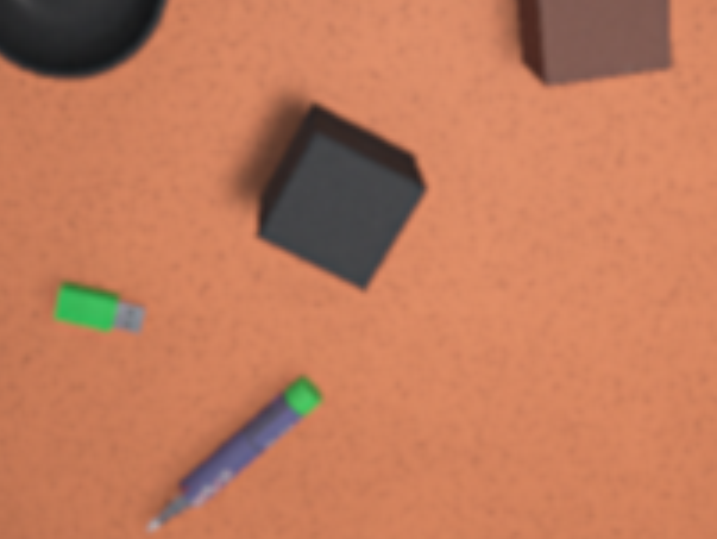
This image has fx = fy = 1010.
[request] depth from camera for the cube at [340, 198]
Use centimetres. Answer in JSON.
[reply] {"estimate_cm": 36.6}
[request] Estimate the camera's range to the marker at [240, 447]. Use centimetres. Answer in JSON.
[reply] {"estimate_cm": 44.3}
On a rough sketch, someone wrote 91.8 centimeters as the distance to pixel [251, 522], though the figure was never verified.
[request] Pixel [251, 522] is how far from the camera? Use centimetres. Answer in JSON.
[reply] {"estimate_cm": 47.6}
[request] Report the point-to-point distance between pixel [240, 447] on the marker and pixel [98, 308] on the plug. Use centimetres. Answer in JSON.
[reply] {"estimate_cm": 8.7}
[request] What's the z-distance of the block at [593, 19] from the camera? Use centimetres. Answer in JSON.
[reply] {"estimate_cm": 35.1}
